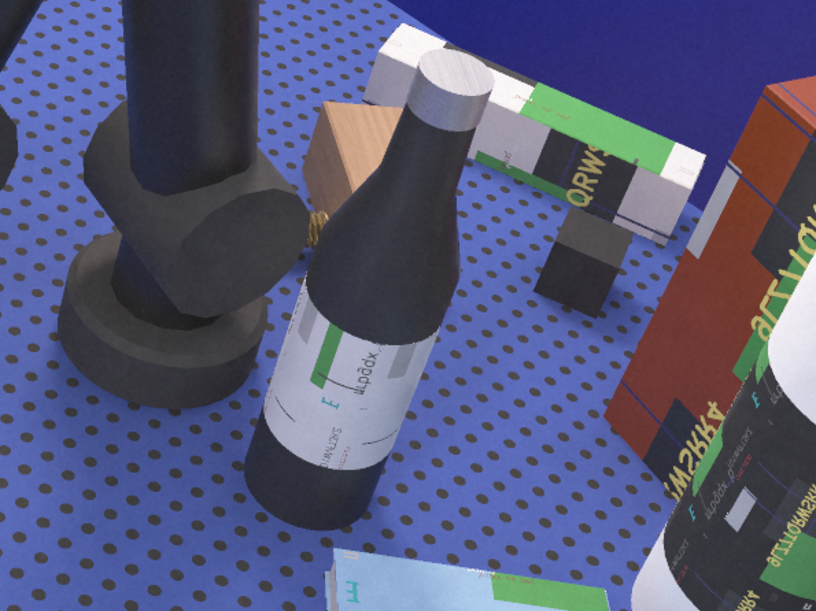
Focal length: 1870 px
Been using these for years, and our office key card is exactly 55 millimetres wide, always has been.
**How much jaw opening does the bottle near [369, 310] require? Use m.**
0.058 m

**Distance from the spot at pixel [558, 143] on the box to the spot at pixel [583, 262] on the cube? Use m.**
0.098 m

